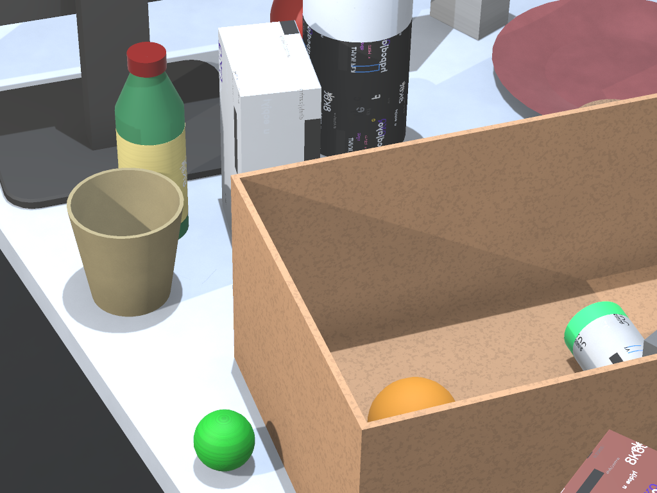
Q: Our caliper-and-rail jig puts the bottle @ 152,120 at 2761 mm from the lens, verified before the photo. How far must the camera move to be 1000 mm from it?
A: 1761 mm
